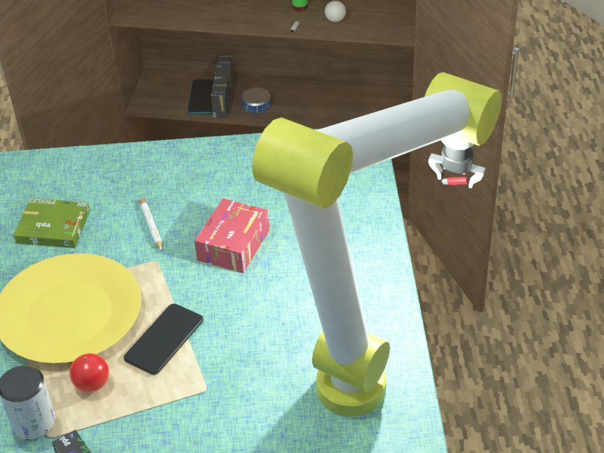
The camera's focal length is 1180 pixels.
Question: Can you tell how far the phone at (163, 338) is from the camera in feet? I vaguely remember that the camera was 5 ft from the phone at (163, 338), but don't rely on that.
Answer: 6.8 ft

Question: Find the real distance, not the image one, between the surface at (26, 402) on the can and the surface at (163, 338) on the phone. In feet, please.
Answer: 1 ft

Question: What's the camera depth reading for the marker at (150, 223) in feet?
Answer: 7.5 ft

